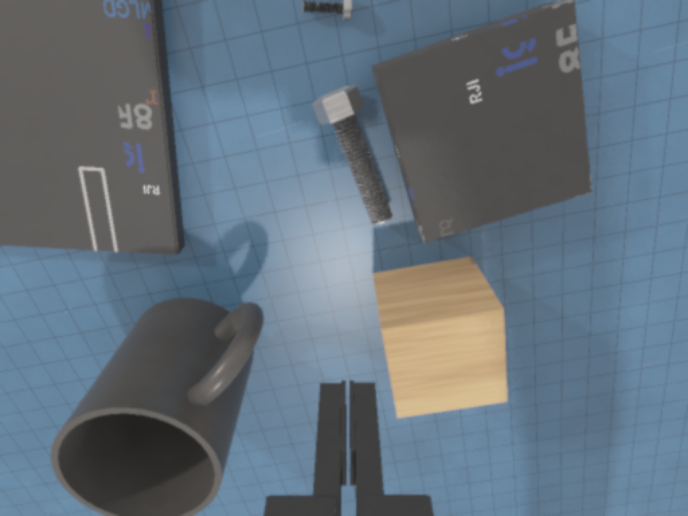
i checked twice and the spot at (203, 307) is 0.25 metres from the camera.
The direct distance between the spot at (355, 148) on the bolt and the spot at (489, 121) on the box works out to 0.06 metres.
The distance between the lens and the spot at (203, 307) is 0.25 metres.
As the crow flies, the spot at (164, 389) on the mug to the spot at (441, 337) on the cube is 0.12 metres.
